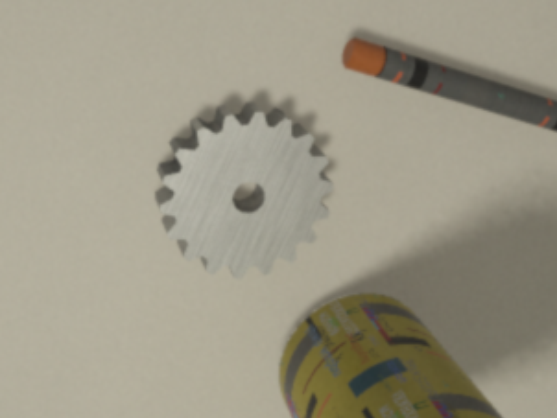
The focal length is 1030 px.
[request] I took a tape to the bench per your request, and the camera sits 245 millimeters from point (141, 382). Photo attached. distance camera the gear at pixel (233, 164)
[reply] 222 millimeters
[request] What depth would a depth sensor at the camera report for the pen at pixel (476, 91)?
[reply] 233 millimeters
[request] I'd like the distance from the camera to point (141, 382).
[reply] 245 millimeters
